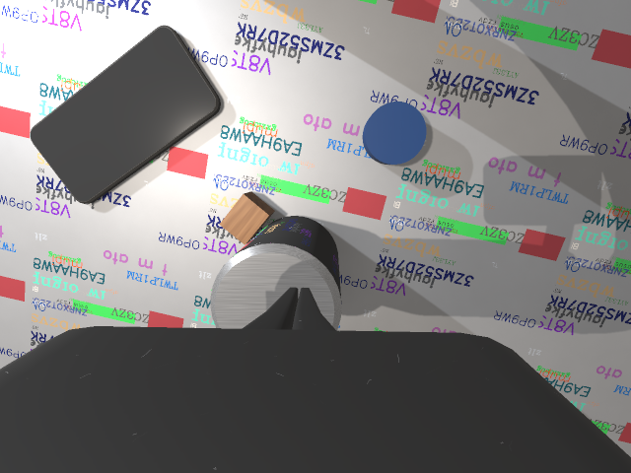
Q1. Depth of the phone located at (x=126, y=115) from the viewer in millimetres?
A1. 259 mm.

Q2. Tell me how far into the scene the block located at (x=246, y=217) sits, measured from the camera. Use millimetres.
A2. 252 mm.

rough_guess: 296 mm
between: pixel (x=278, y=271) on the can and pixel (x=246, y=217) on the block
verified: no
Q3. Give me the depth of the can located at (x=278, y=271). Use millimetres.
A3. 172 mm.

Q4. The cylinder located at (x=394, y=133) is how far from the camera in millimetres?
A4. 238 mm.

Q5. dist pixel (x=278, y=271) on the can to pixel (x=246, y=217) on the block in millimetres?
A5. 93 mm.

